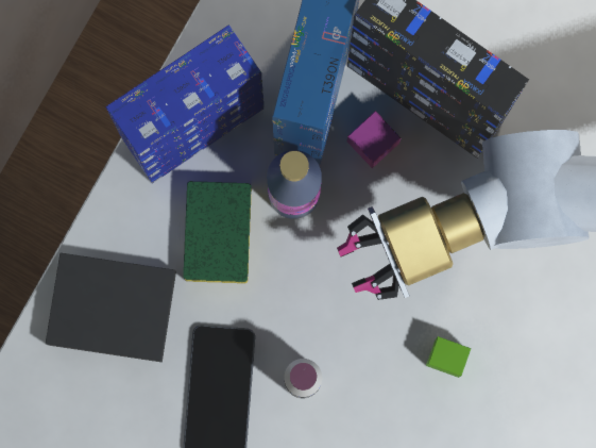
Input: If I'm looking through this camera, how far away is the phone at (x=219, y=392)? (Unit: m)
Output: 2.44 m
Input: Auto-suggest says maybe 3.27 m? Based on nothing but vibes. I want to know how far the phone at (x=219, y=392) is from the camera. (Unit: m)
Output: 2.44 m
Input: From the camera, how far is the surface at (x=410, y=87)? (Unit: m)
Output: 2.36 m
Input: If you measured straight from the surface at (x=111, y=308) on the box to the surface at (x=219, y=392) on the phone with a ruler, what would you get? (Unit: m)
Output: 0.16 m
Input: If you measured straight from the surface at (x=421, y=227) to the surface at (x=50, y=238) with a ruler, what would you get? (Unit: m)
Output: 1.23 m
